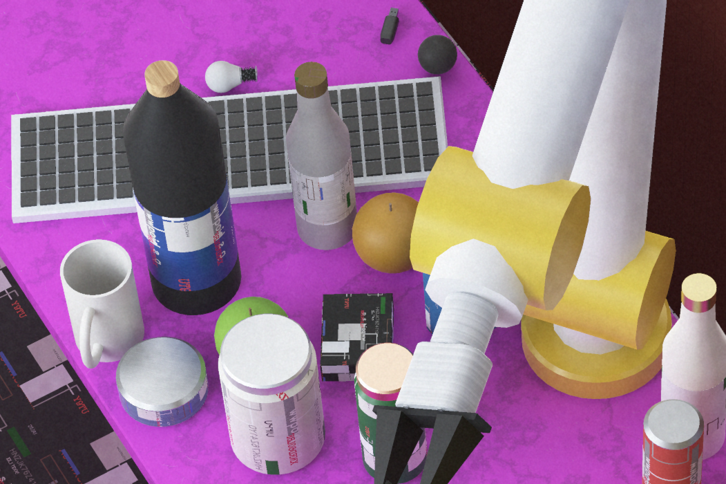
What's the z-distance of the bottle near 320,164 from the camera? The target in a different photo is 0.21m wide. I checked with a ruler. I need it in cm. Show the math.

True span ≈ 5.9 cm
Edges: (288, 158), (350, 152)
Apparent span = √((350 − 288)² + (158 − 152)²) = 62 px
Focal length ≈ 3220 px
Depth = focal length × true span ÷ apparent span = 3220 × 5.9 ÷ 62 = 306.4 cm
